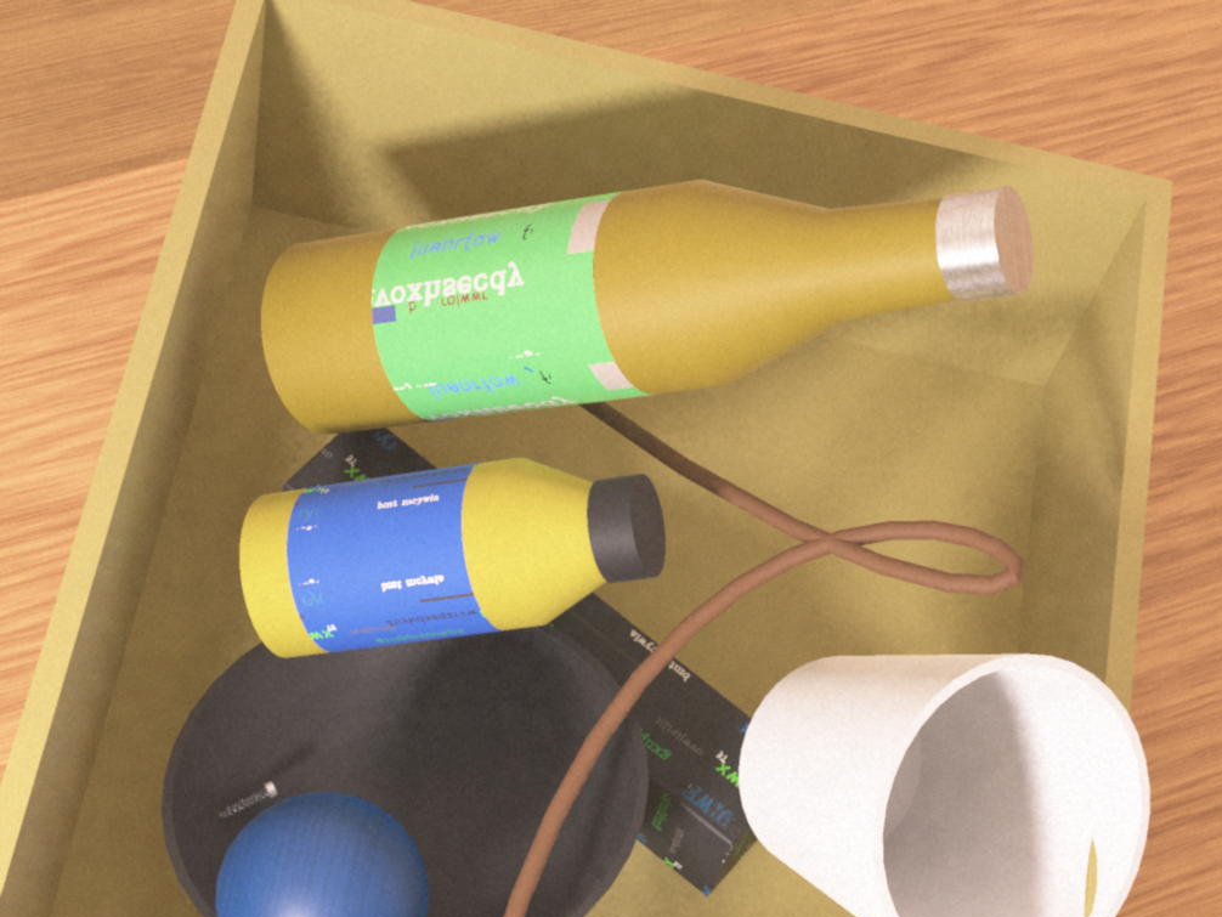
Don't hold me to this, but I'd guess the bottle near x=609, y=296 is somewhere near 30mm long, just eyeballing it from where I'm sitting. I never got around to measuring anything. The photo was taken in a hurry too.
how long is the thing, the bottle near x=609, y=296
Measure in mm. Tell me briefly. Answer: The longest visible dimension of the bottle near x=609, y=296 is 235mm.
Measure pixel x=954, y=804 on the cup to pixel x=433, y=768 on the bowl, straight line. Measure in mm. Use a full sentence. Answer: A straight line from pixel x=954, y=804 on the cup to pixel x=433, y=768 on the bowl would be 158mm long.
